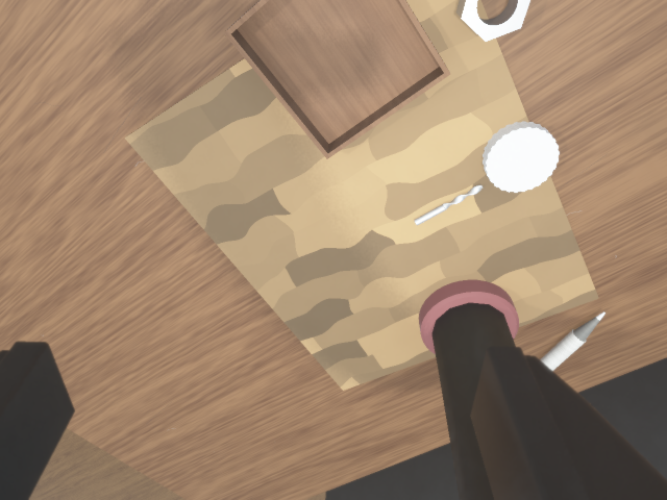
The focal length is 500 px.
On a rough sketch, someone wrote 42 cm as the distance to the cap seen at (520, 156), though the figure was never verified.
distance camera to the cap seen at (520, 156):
37.8 cm
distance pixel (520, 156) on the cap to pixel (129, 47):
29.4 cm
